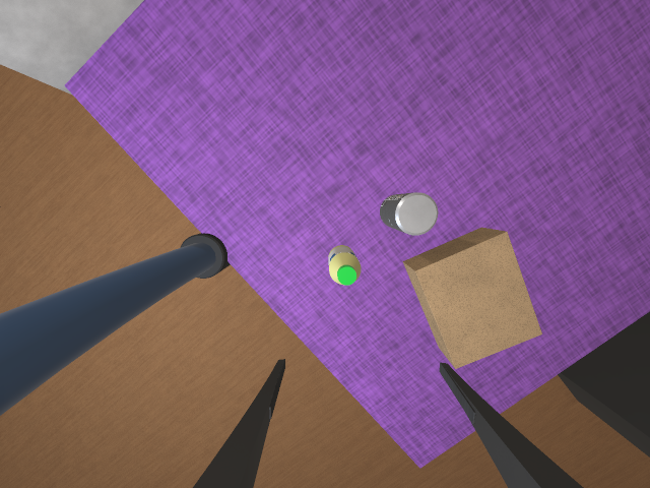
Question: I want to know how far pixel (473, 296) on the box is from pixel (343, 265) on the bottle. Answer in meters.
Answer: Approx. 0.251 m.

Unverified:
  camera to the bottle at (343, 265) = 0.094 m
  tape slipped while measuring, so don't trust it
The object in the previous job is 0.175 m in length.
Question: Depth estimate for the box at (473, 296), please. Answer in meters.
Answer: Approx. 0.464 m.

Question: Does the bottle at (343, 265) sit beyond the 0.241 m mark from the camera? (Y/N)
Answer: Y.

